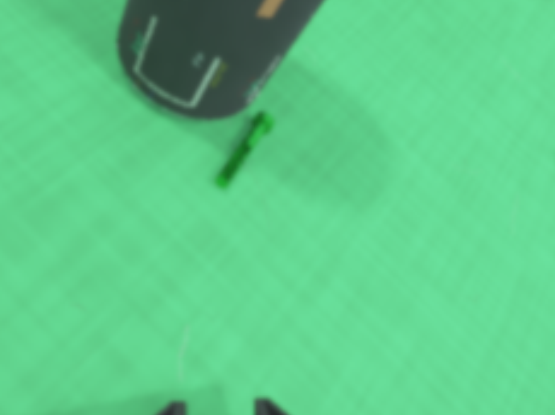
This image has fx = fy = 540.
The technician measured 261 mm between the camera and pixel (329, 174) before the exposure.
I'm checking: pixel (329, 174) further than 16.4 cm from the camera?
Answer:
Yes.
